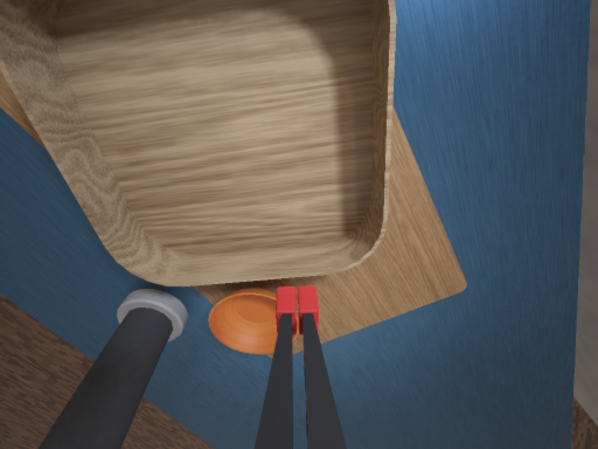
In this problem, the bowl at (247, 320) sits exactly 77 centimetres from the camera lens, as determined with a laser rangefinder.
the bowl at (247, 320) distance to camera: 77 centimetres
